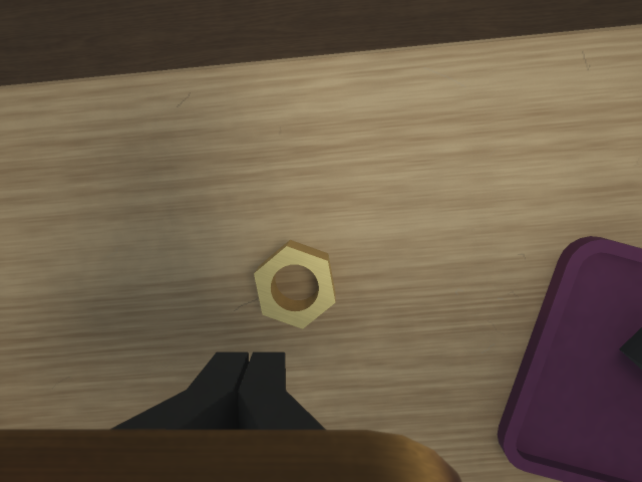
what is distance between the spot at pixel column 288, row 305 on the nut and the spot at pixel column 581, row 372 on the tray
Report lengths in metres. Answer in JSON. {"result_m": 0.167}
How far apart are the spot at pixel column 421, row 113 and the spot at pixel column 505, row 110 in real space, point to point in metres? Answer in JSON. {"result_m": 0.043}
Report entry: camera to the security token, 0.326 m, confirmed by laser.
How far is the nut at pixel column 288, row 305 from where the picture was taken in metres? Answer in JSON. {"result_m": 0.269}
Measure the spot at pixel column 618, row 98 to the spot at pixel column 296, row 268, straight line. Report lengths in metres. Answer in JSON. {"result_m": 0.189}
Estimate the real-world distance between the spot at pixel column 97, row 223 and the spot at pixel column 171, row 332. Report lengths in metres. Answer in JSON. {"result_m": 0.073}
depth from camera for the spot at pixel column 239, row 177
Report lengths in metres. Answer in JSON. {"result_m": 0.271}
